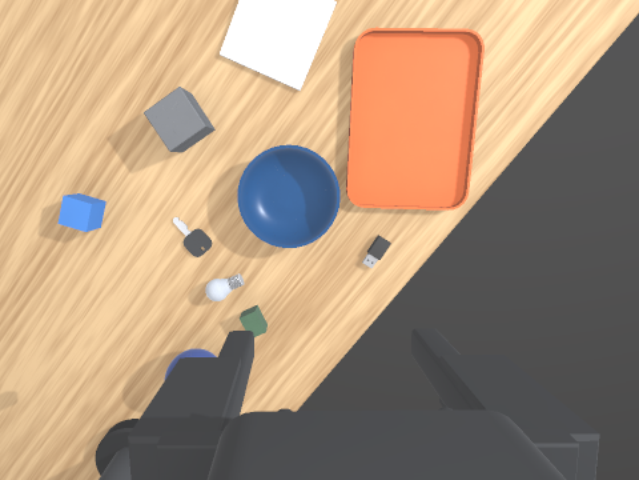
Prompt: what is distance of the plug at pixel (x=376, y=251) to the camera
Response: 42.6 cm

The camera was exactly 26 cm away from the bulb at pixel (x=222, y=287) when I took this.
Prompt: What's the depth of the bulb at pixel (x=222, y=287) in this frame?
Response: 26 cm

